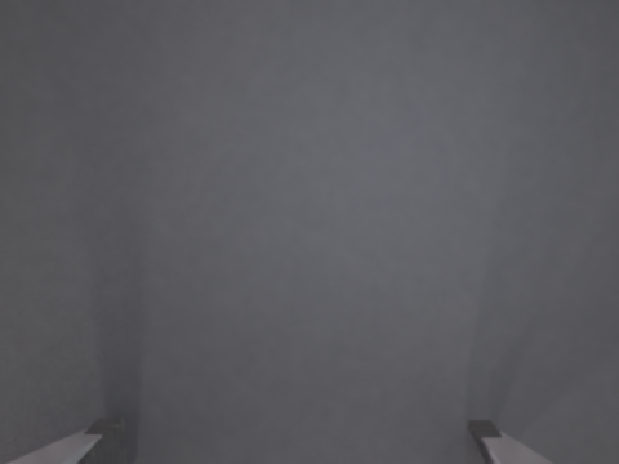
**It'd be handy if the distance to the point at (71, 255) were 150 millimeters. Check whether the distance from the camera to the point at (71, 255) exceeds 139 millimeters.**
Nope.

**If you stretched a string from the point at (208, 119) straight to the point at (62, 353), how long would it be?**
54 millimeters.

